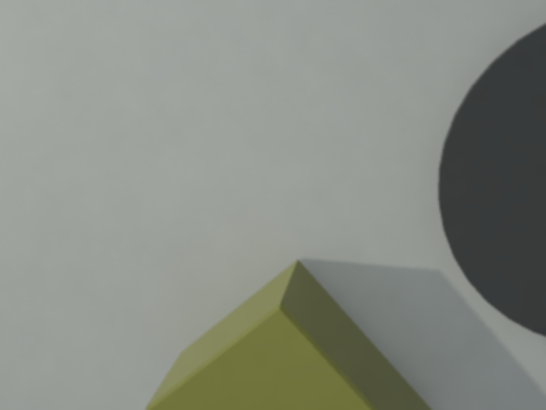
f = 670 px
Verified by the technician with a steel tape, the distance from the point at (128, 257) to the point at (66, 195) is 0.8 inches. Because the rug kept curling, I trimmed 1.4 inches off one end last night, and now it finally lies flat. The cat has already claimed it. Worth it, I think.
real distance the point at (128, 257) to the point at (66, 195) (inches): 0.8
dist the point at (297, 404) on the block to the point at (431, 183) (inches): 2.1
